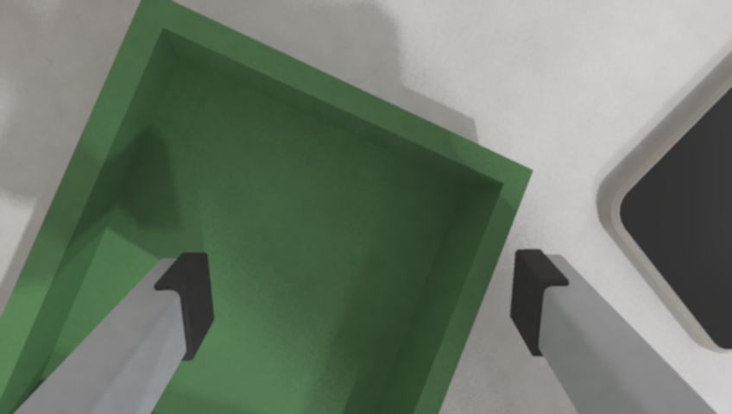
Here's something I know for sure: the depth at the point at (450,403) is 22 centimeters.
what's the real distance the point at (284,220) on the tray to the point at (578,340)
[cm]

It comes to 11.7cm.

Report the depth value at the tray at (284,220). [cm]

19.9cm from the camera.

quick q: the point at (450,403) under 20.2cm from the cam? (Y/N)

N.

